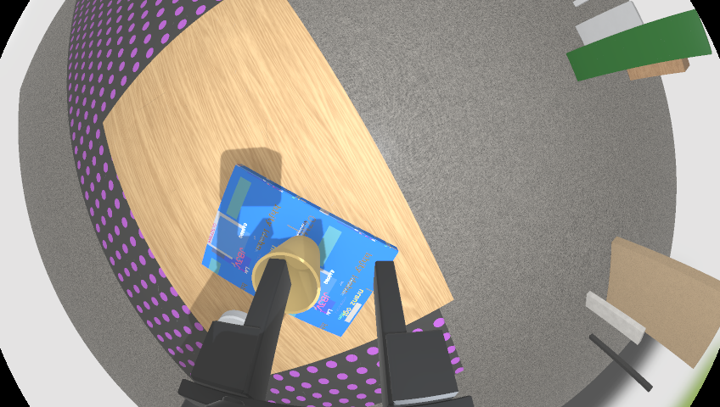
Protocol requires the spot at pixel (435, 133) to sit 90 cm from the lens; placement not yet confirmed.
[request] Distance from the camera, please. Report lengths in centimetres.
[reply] 109.8 cm.
